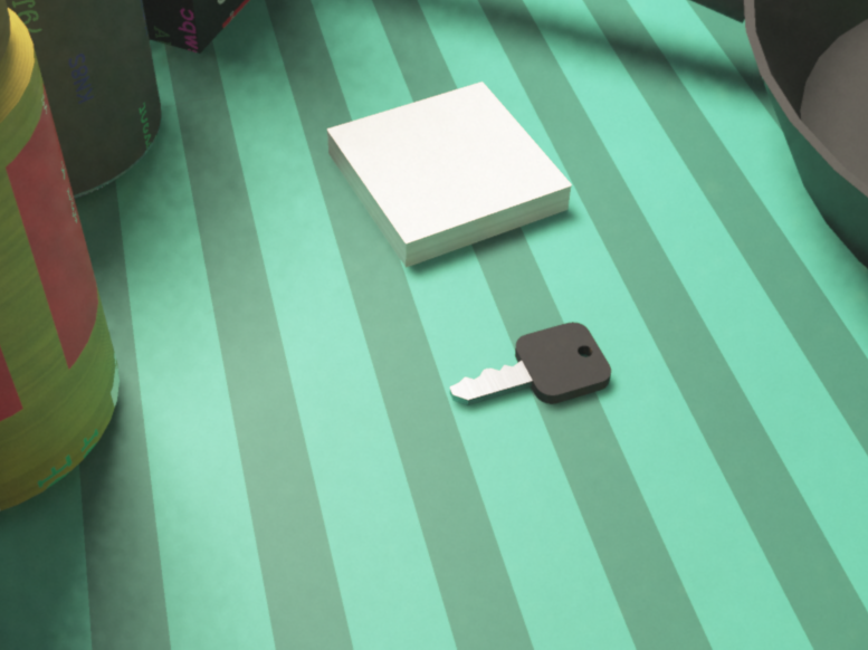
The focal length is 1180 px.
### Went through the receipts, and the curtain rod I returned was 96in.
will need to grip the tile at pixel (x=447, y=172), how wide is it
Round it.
I'd put it at 2in.

